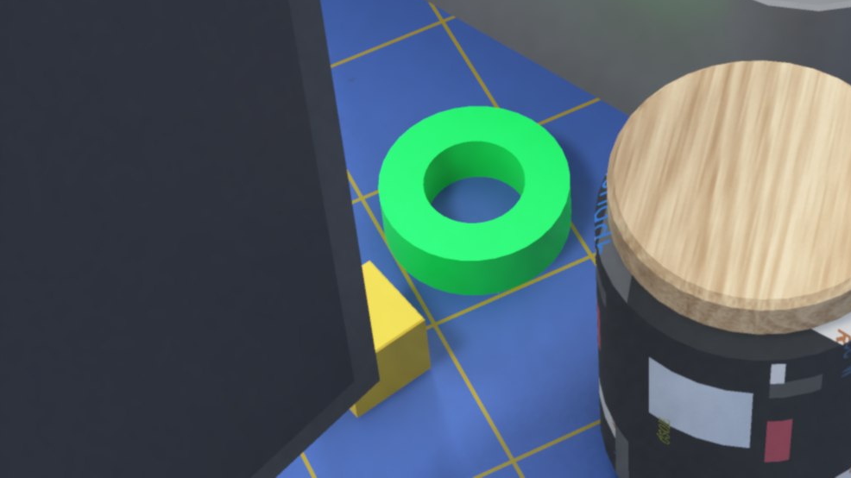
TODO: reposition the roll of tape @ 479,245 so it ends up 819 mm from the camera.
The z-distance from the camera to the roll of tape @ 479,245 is 773 mm.
